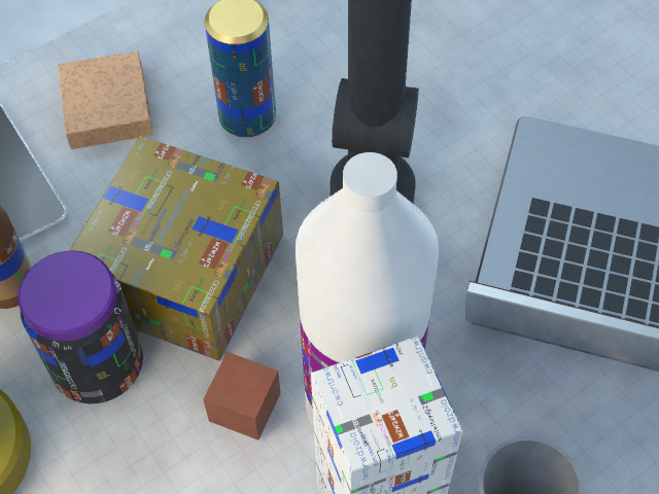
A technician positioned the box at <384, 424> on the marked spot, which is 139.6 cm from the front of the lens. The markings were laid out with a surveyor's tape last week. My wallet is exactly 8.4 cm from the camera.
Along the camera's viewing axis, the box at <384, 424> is 139.6 cm out.
